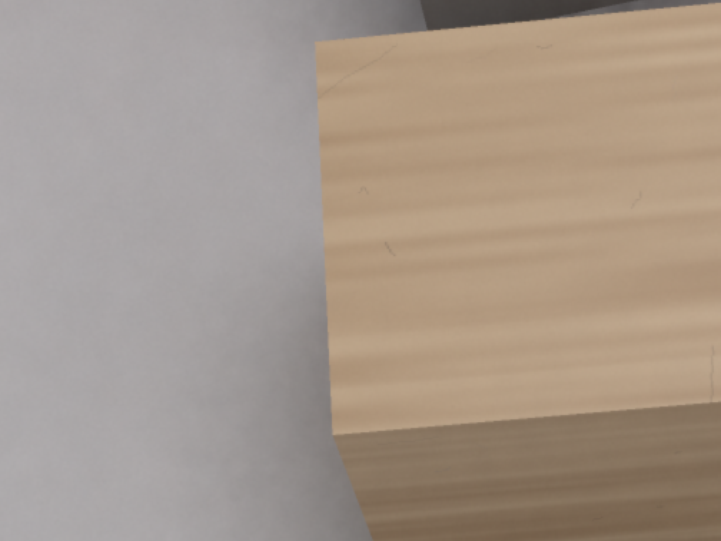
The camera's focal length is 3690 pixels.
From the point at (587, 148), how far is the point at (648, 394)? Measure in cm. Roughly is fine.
About 3 cm apart.
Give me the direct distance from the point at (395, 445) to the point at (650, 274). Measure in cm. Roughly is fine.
About 3 cm, straight-line.
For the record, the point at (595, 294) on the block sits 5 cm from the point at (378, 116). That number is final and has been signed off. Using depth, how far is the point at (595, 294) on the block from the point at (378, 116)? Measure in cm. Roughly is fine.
No need to estimate: it's 5 cm.
